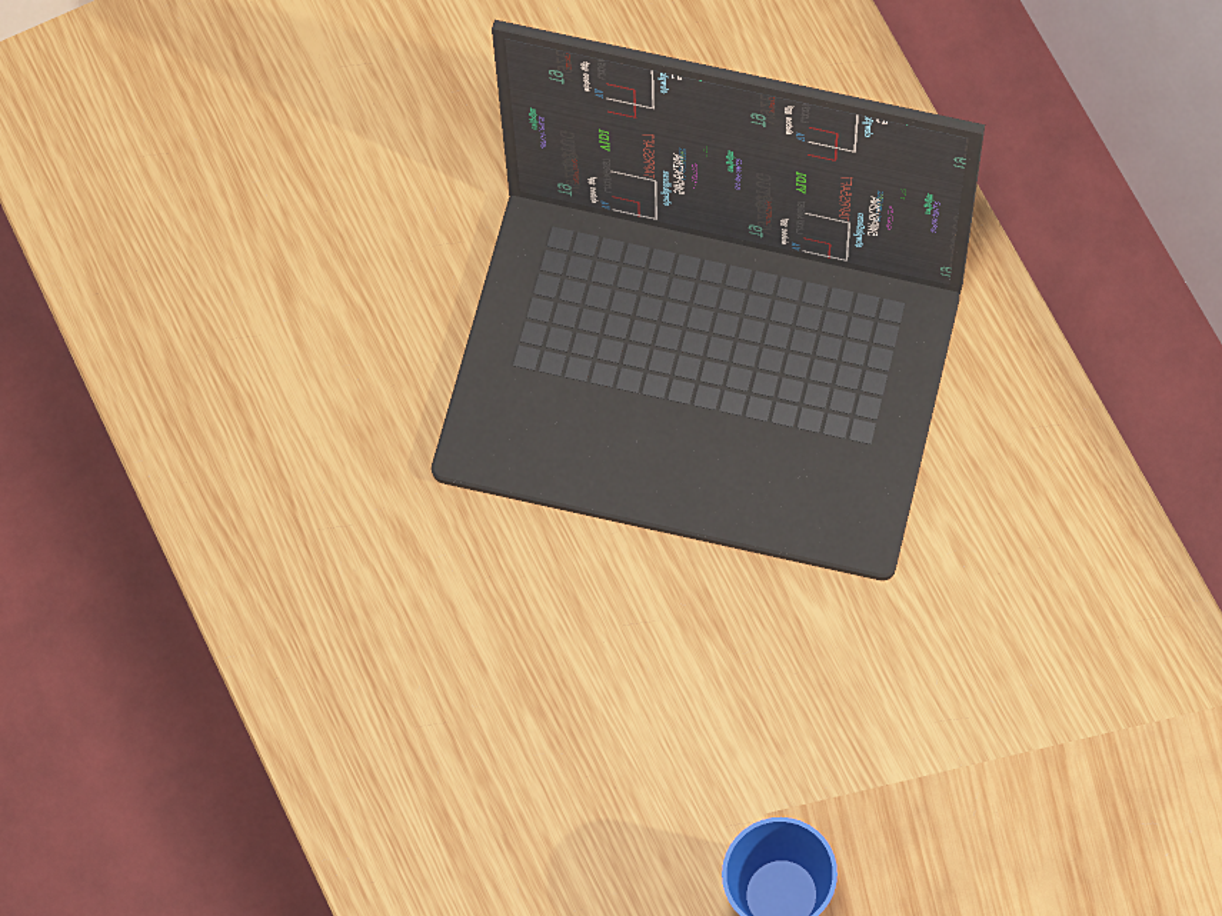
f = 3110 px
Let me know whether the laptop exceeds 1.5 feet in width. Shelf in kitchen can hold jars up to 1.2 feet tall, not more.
no
